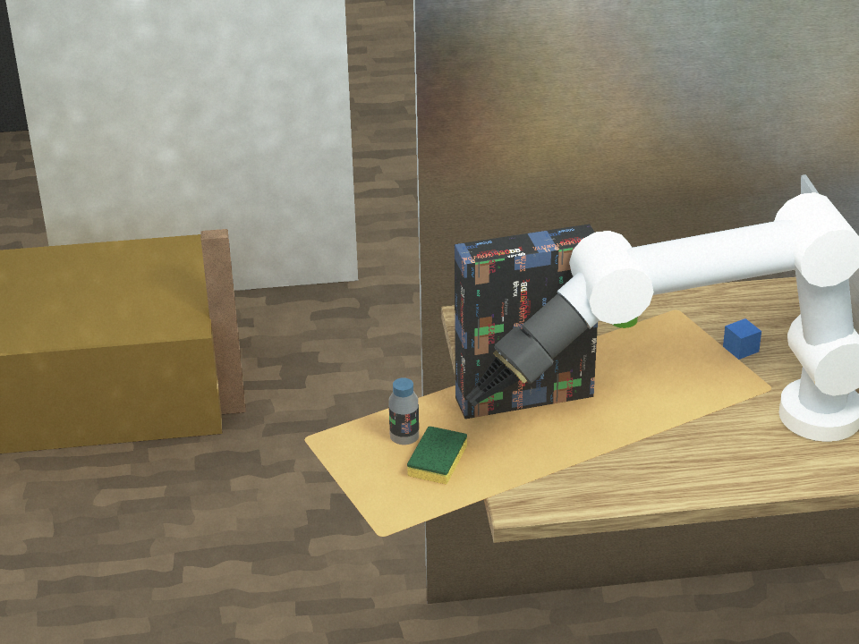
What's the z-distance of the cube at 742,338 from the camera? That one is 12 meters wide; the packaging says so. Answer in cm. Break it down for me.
12 meters can't be right, so I'll go by the picture.
True span ≈ 6.4 cm
Edge pixels: (723, 345), (761, 332)
Span in pixels = √((761 − 723)² + (345 − 332)²) = 40 px
Focal length ≈ 1630 px
Depth = focal length × true span / span in pixels = 1630 × 6.4 / 40 = 260.8 cm
